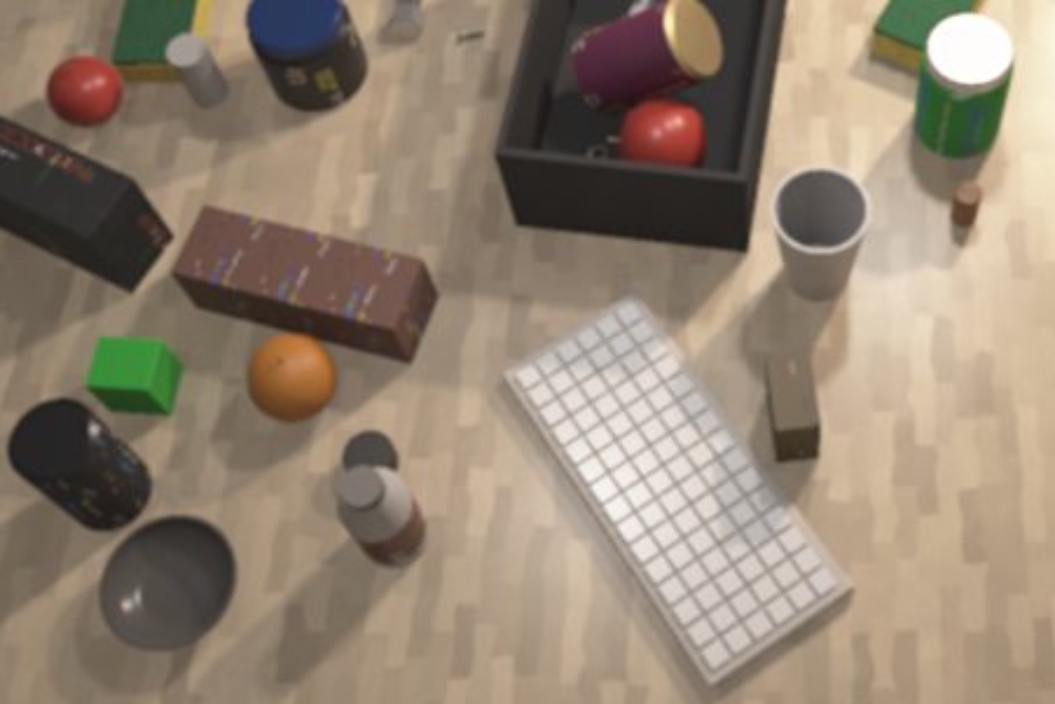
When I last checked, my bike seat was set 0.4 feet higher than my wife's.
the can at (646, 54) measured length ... 0.4 feet
